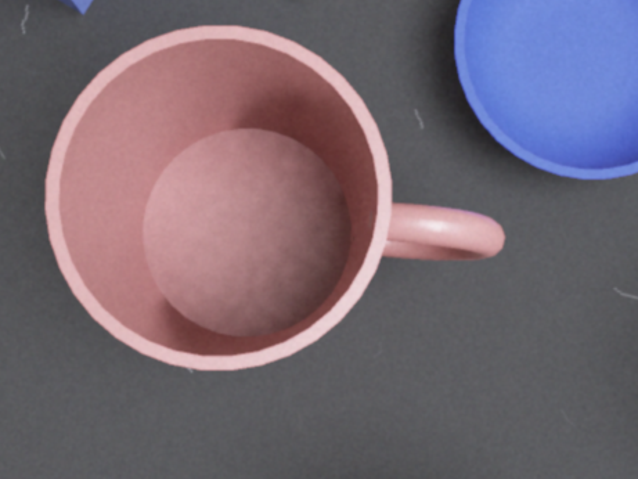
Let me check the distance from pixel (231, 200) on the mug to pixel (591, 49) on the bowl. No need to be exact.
Just about 14 cm.
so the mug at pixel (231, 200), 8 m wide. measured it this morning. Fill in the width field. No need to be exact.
That 8 m doesn't fit this picture. I'd estimate 8 cm.
